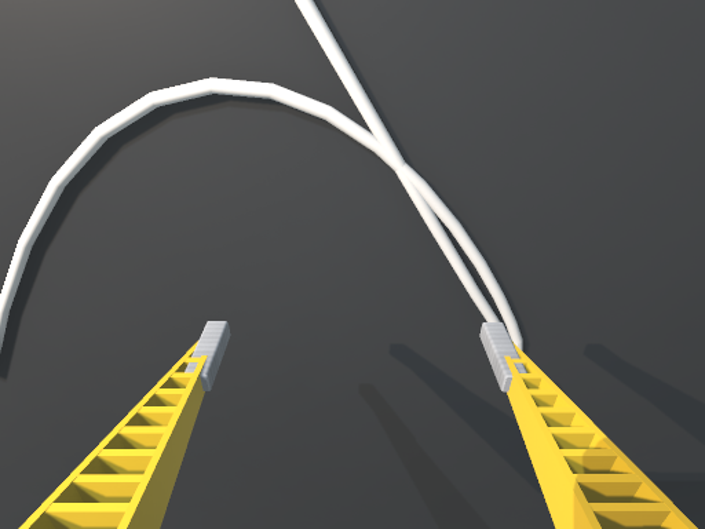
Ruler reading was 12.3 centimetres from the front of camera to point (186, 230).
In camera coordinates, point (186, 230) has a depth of 12.3 centimetres.
